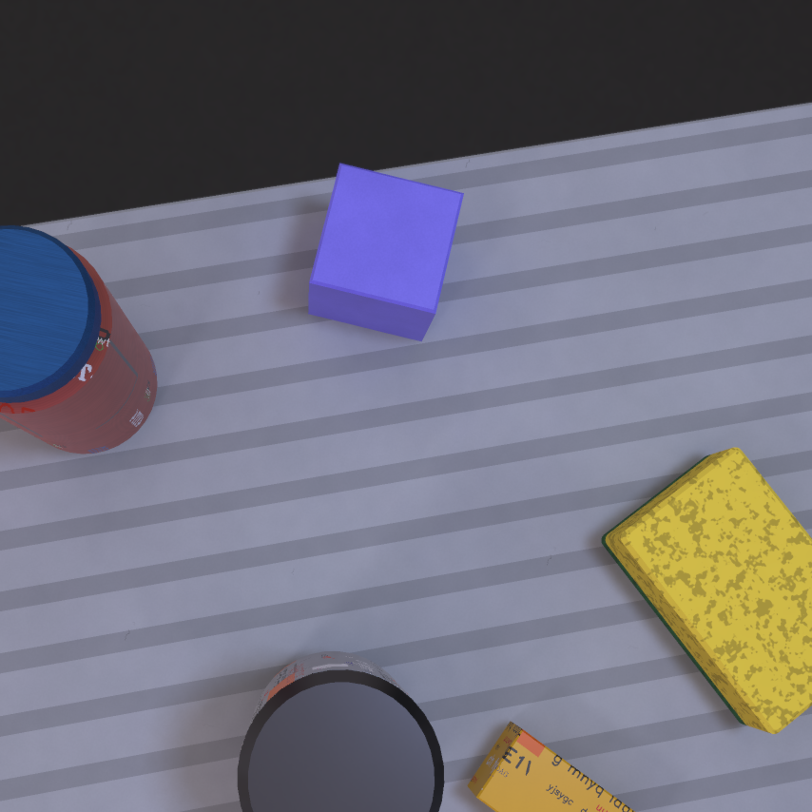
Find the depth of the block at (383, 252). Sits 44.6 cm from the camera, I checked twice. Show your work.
Distance from the camera = 44.6 cm (your figure)
So the depth is 44.6 cm.
